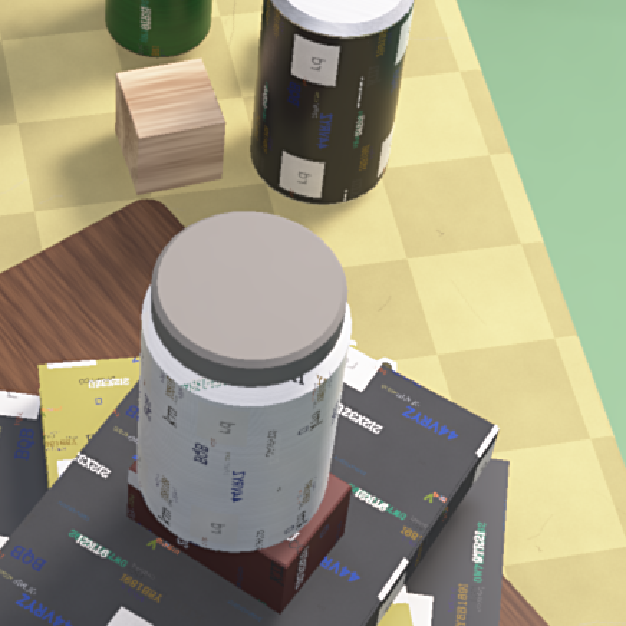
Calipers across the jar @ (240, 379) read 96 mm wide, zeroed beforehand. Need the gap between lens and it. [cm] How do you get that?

Physical size = 9.6 cm (as stated)
Edges: (139, 378), (341, 384)
Size in pixels = √((341 − 139)² + (384 − 378)²) = 202 px
Focal length ≈ 2240 px
Distance = focal length × physical size / size in pixels = 2240 × 9.6 / 202 = 106.5 cm
